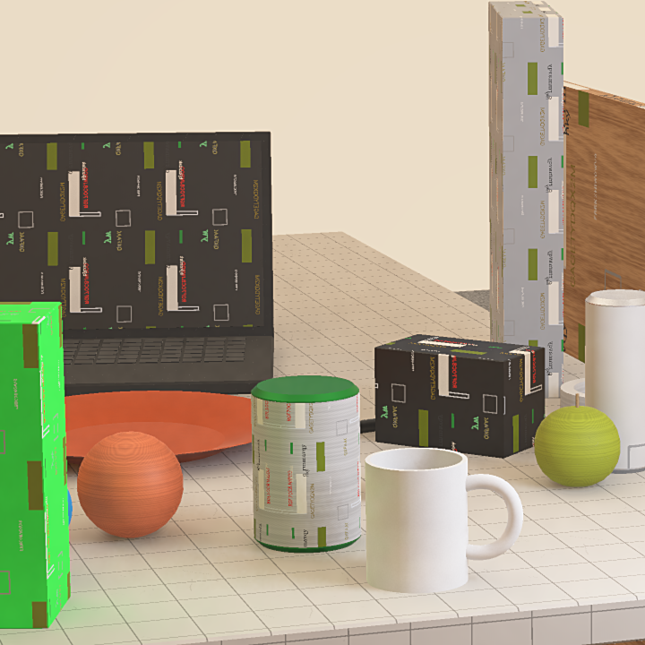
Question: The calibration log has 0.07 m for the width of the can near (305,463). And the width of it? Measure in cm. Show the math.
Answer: True size = 7.0 cm (given)
So the width is 7.0 cm.
